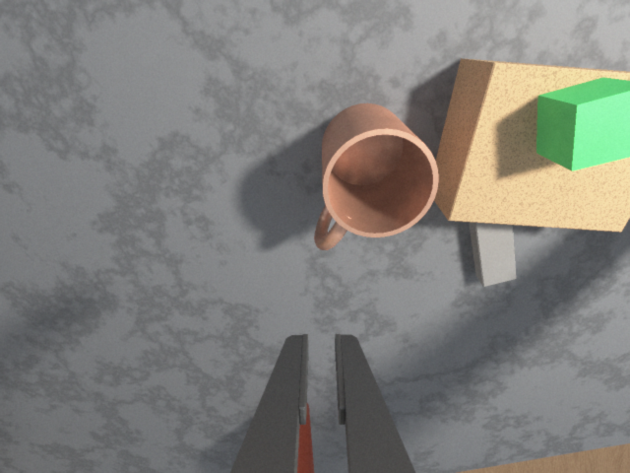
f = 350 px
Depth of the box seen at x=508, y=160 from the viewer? ~22.4 cm
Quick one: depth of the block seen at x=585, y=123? ~17.8 cm
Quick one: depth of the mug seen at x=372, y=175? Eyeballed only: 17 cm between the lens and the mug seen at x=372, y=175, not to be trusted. ~28.3 cm
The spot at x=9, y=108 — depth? ~26.4 cm
